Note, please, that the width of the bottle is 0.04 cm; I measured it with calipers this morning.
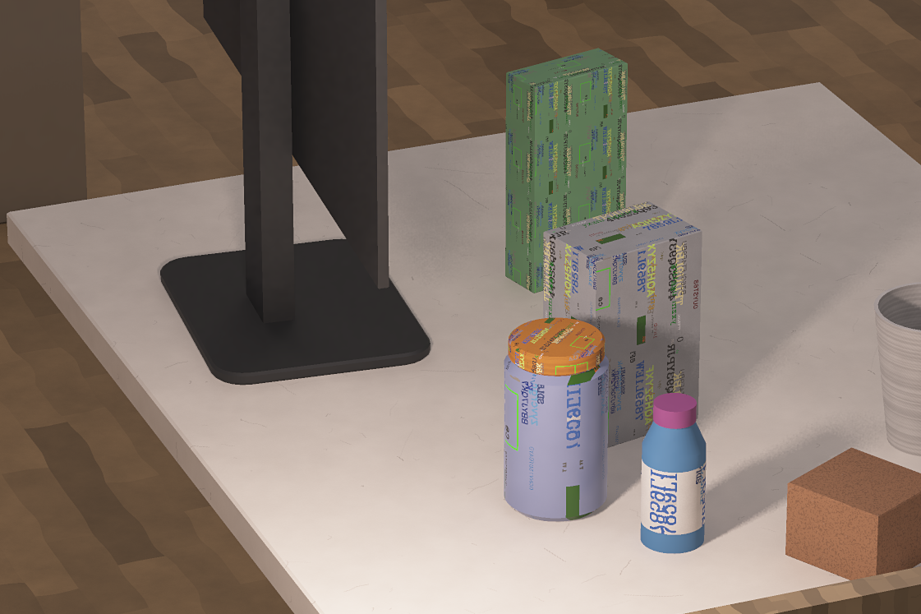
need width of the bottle I think there's been a mix-up: it looks like 0.04 m, not 0.04 cm.
